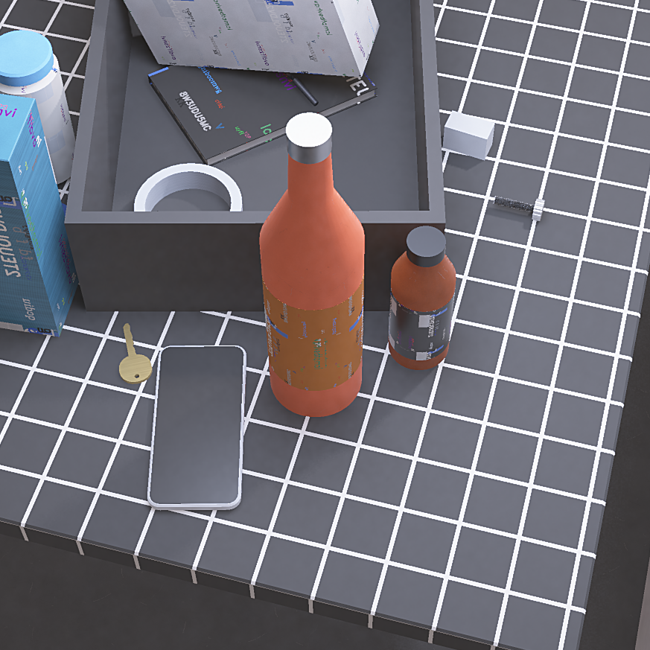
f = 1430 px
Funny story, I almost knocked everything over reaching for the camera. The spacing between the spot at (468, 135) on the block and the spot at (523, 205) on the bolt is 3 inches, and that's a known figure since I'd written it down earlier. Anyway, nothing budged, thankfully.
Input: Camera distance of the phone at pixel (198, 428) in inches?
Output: 40.2 inches
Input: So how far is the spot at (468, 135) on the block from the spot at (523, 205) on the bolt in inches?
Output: 3 inches
